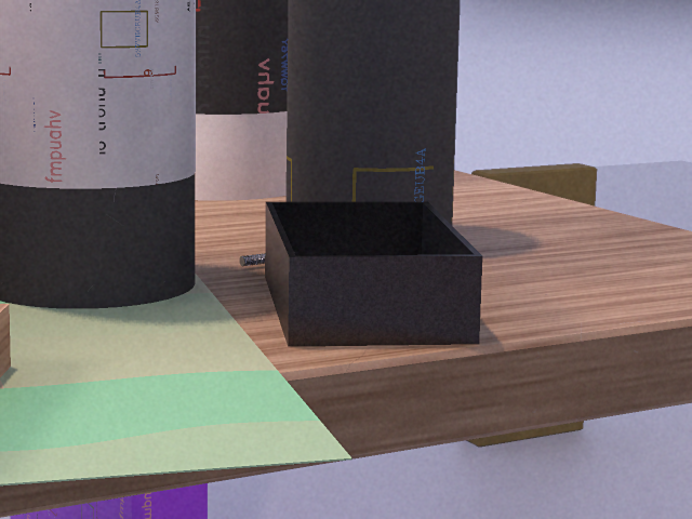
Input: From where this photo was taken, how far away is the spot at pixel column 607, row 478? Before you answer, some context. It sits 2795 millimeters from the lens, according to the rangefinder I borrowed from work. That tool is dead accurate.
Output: 2795 millimeters.
